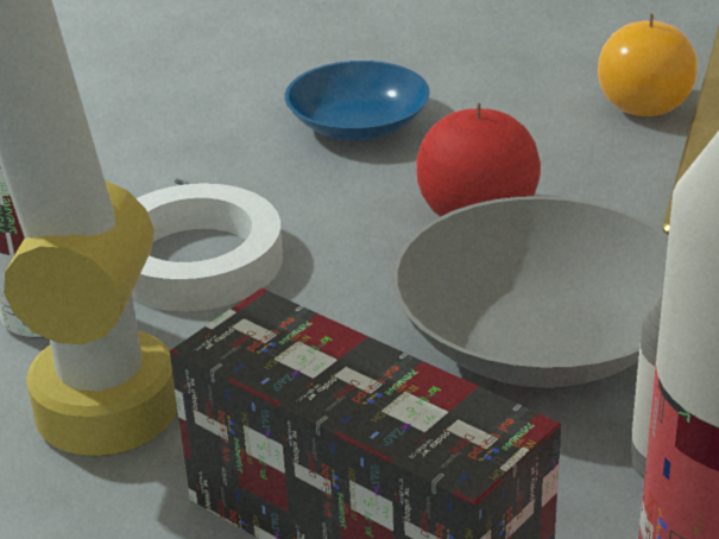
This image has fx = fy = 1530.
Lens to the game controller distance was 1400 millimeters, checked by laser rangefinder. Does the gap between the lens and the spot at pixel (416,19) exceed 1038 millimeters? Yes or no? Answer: yes
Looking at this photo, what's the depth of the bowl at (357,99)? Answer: 1148 millimeters
